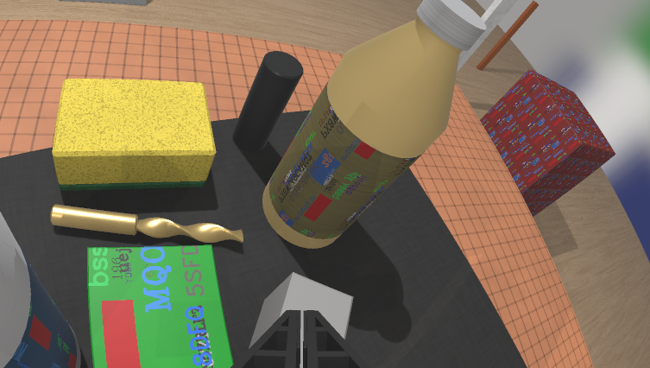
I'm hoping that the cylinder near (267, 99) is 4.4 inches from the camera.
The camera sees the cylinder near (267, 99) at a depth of 9.5 inches.
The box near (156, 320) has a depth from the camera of 6.2 inches.
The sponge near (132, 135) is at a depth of 7.8 inches.
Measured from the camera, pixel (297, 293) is 7 inches away.
